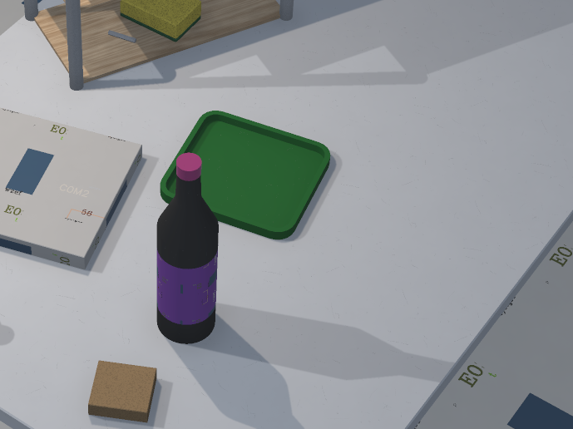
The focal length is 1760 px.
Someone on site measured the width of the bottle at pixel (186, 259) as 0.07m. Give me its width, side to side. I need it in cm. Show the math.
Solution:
Actual size = 7.0 cm, as given
No estimate is needed, so the answer is 7.0 cm.
